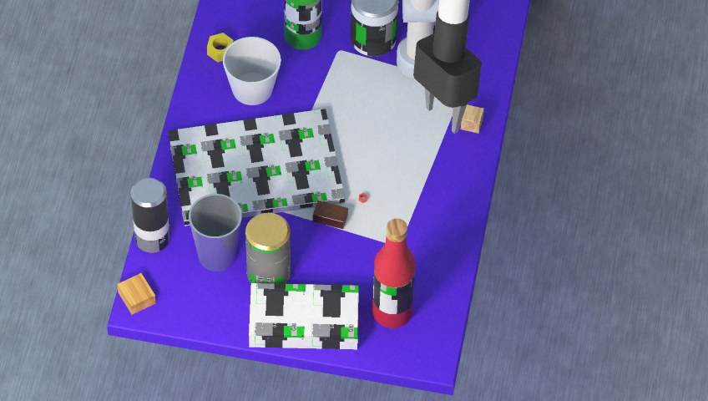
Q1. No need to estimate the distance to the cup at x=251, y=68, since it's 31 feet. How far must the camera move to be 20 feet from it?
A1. 11 feet.

